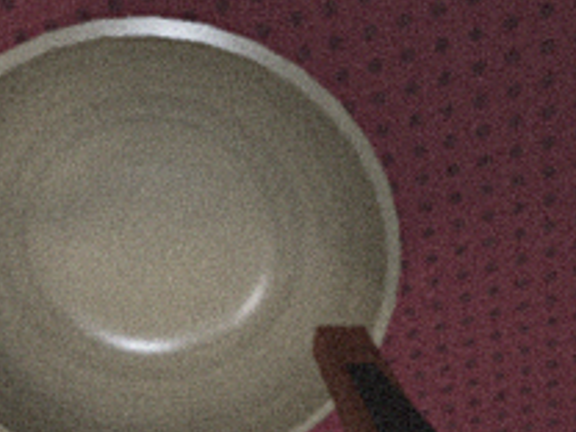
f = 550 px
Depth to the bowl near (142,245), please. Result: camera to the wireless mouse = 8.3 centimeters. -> 15.7 centimeters
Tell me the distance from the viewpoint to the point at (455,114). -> 16.8 centimeters
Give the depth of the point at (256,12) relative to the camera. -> 14.8 centimeters
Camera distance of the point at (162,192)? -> 15.3 centimeters
